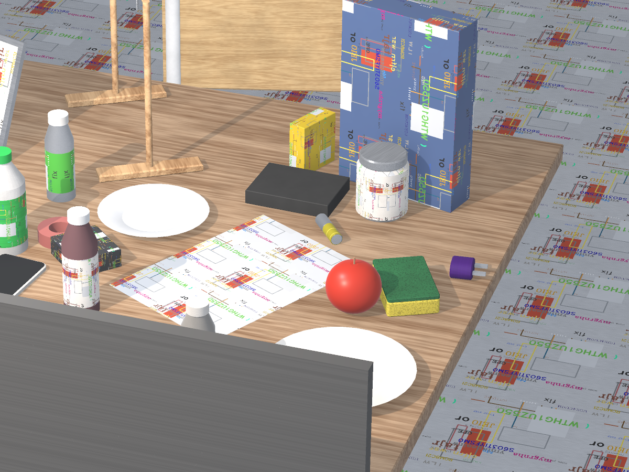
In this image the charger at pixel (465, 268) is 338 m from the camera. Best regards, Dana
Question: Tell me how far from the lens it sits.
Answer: It looks closer to 338 cm, so I'd double-check that 338 m.

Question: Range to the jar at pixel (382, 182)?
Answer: 349 cm.

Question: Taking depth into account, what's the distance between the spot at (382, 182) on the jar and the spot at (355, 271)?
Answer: 26 cm.

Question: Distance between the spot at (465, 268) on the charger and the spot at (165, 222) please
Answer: 46 cm.

